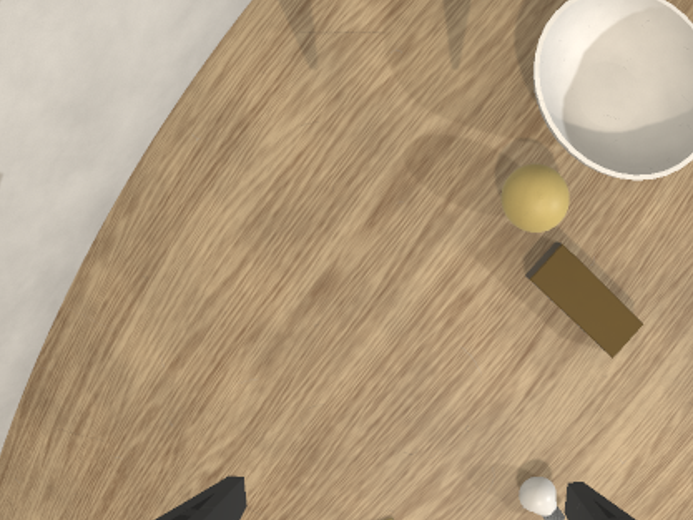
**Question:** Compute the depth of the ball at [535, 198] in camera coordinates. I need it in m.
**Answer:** Relative to the camera, the ball at [535, 198] sits at a depth of 0.29m.

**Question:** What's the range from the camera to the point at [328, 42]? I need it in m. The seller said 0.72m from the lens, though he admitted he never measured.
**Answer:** The camera depth at the point at [328, 42] is 0.344m.

